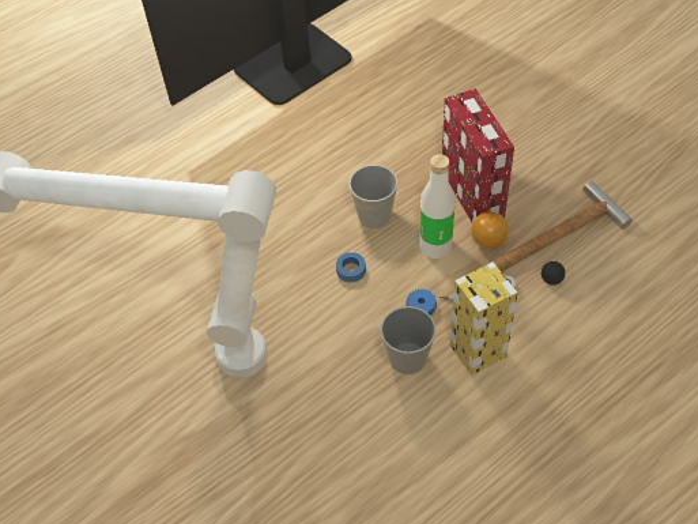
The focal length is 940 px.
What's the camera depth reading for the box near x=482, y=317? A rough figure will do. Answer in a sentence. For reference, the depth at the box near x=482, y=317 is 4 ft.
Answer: The camera is separated from the box near x=482, y=317 by 4 ft.
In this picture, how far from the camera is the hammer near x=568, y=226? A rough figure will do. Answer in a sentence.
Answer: The hammer near x=568, y=226 has a depth from the camera of 5 ft.
